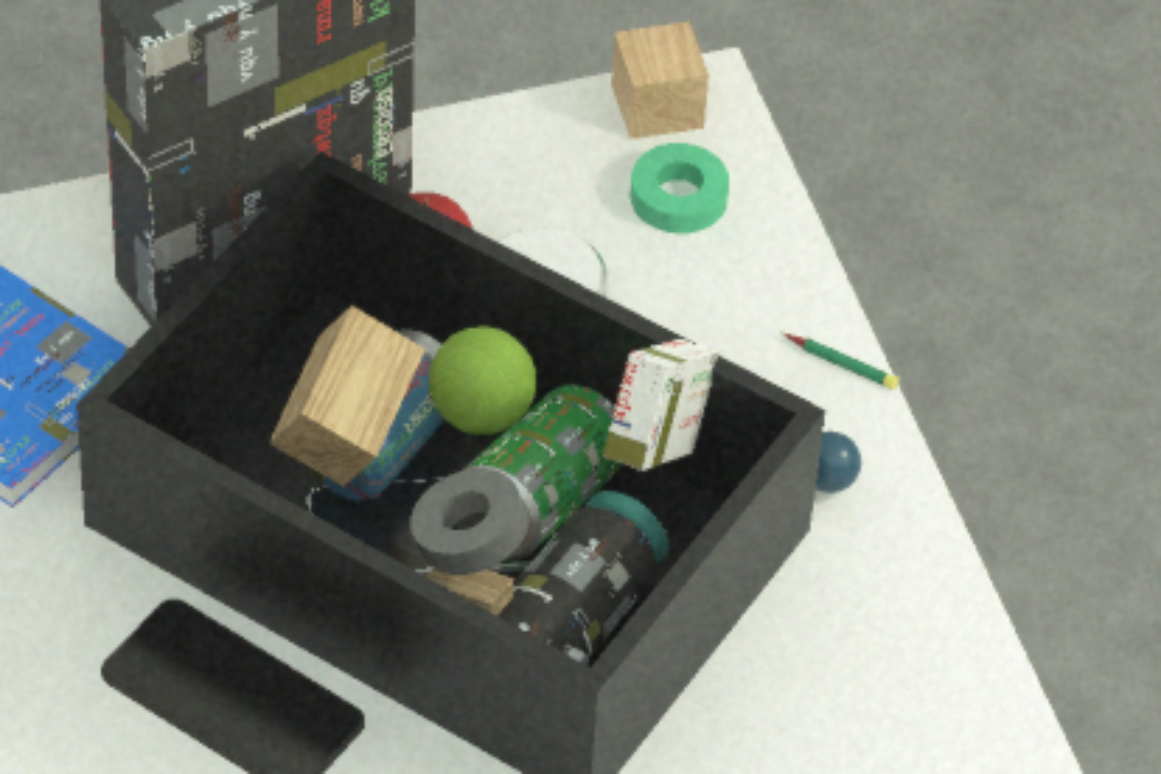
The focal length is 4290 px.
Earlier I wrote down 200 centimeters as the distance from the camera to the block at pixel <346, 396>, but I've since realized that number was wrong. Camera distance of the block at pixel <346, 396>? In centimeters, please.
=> 262 cm
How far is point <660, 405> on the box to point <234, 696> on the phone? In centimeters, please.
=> 32 cm
